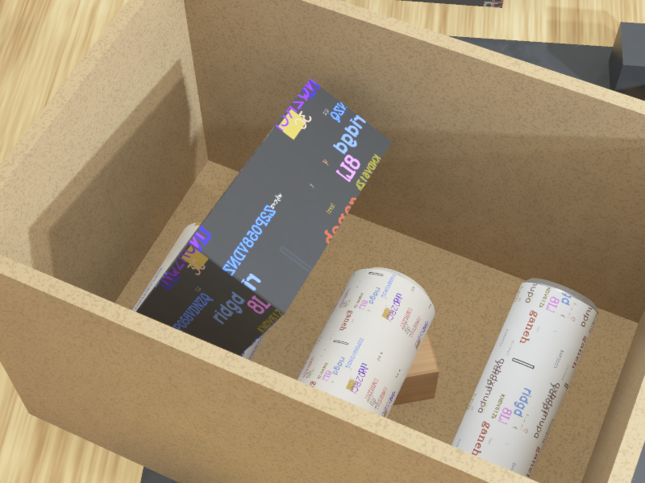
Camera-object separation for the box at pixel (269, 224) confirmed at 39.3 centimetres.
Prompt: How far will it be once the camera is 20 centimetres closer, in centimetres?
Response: It works out to 19.3 centimetres.

